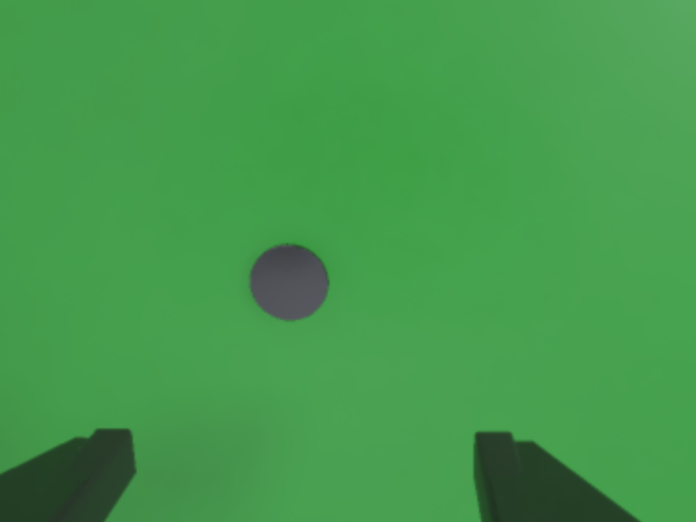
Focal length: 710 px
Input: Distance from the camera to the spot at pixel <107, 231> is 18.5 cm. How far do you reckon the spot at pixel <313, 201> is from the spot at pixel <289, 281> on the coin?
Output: It comes to 2.2 cm.
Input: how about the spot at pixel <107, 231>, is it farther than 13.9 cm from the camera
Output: Yes.
